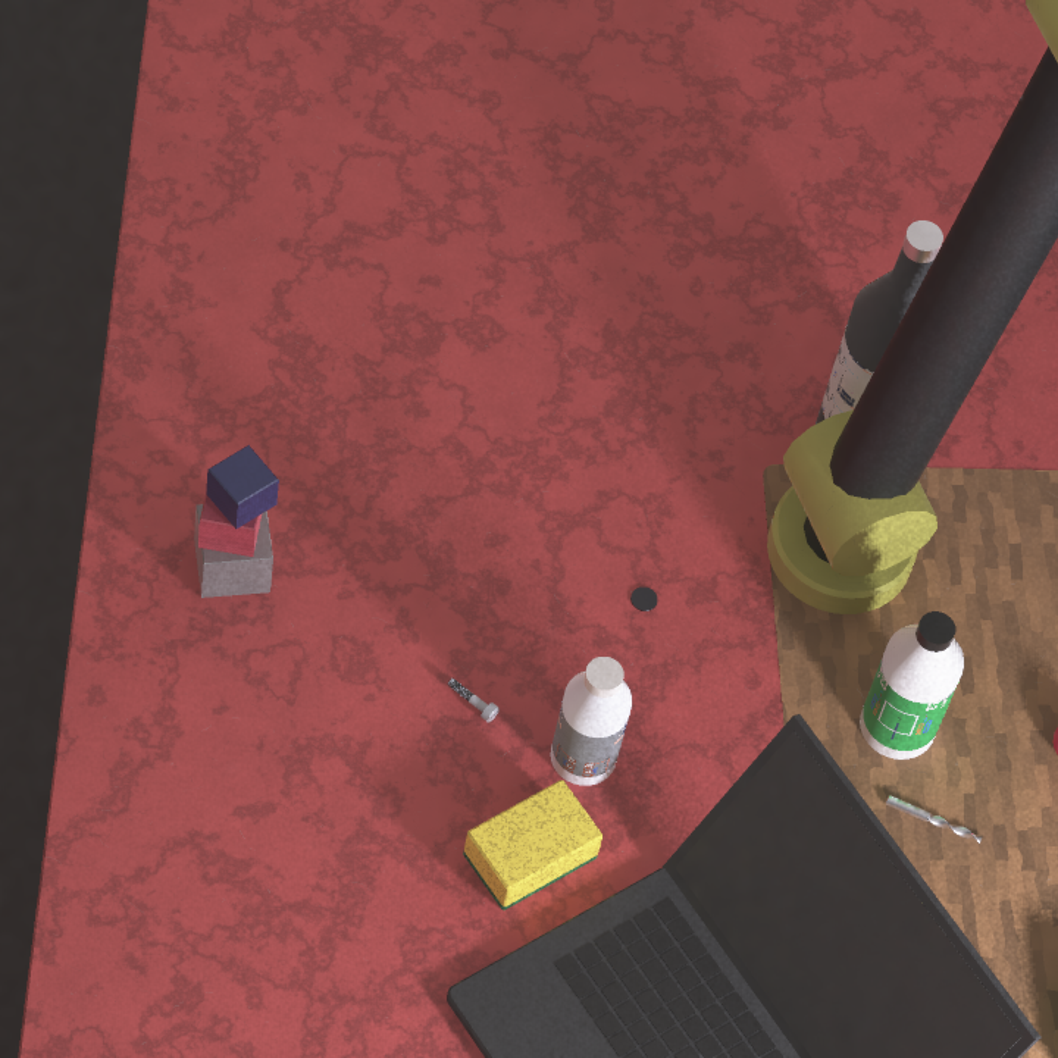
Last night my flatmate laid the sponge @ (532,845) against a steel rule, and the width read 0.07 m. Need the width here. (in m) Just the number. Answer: 0.07
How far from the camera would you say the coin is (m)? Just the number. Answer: 3.35
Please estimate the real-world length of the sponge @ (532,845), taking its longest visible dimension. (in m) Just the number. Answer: 0.1
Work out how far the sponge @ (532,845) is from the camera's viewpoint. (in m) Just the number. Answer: 3.16
